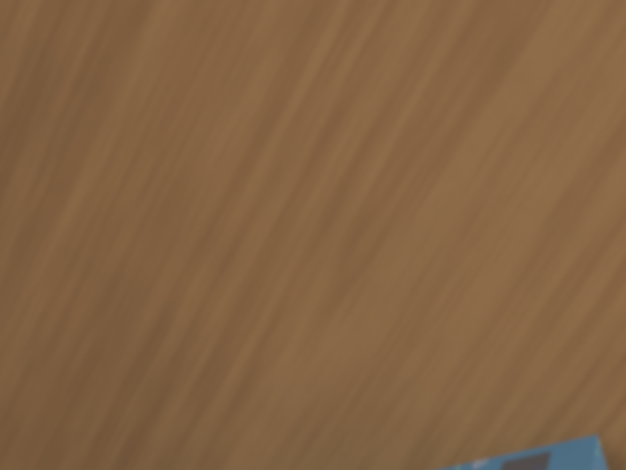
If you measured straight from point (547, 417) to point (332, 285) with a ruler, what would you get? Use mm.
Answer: That's roughly 70 mm.
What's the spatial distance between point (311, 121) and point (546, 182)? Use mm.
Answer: Around 64 mm.
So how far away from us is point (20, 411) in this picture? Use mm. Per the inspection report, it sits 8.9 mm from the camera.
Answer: That 8.9 mm doesn't fit this picture. I'd estimate 314 mm.
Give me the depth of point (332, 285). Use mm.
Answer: 272 mm from the camera.
